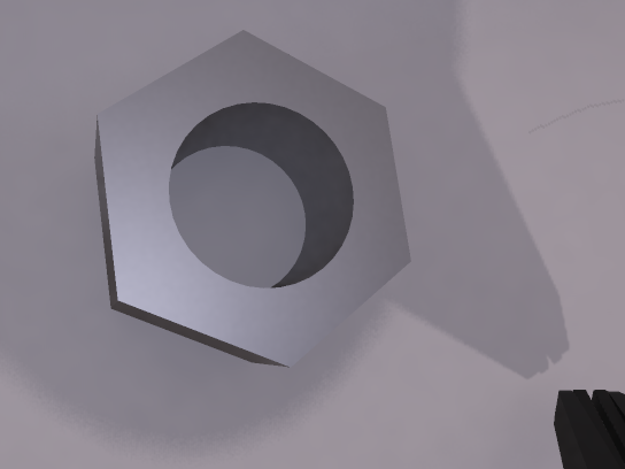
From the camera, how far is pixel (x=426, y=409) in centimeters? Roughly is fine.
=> 9cm
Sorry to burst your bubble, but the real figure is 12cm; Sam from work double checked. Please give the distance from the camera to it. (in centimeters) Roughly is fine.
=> 12cm
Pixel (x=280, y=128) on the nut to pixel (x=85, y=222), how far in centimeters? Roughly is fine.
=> 4cm
